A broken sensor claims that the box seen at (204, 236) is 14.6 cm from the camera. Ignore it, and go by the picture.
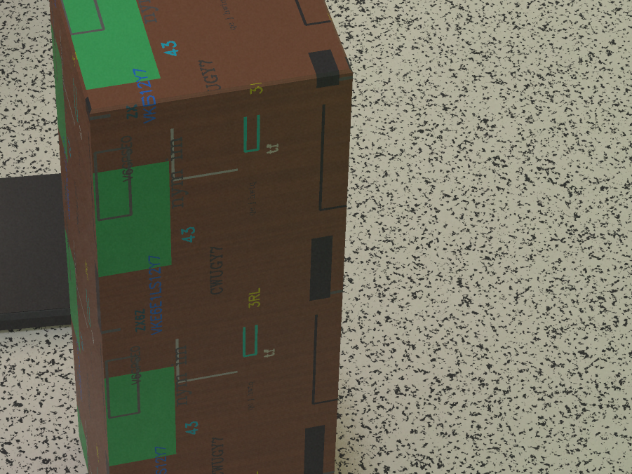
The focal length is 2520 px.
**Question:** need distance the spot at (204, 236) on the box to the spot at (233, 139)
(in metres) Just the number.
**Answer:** 0.037

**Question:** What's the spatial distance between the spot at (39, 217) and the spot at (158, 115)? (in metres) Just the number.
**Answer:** 0.255

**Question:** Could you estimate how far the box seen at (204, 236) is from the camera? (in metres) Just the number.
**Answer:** 0.708

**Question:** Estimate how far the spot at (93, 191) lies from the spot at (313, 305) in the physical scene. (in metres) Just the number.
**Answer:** 0.088

